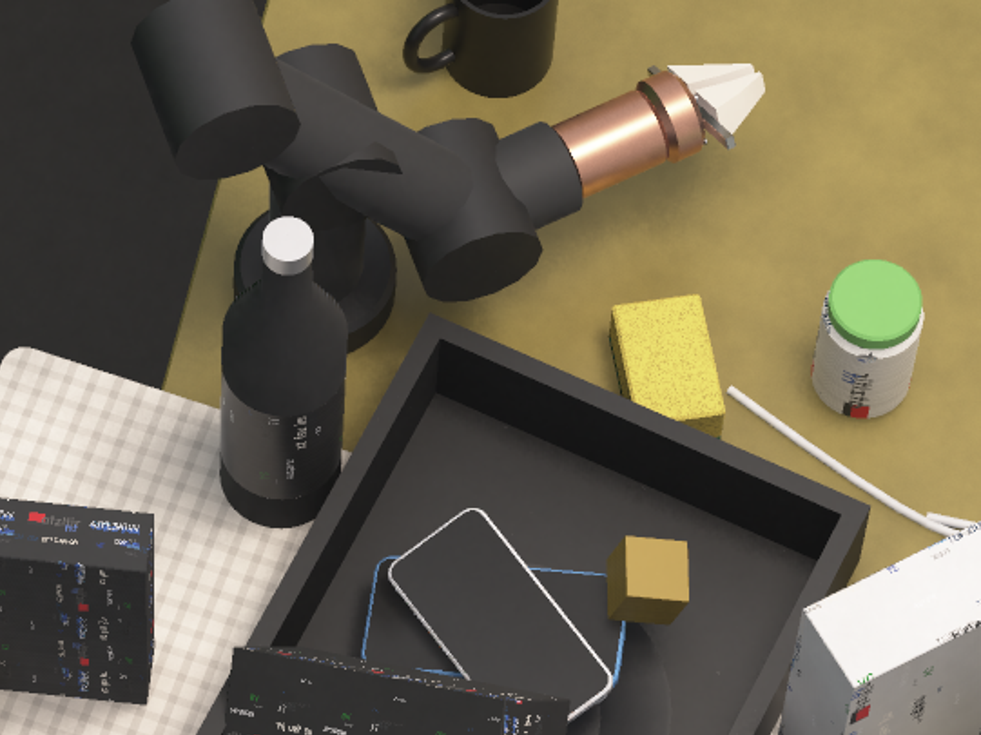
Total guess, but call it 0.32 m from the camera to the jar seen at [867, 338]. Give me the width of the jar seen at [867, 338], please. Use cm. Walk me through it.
Depth: about 406.1 cm
Edges: (818, 328), (916, 348)
Size in the image = sqrt((916 - 818)^2 + (348 - 328)^2) = 100 px
Focal length: about 6560 px
Actual size = depth * size in the image / focal length = 406.1 * 100 / 6560 = 6.2 cm
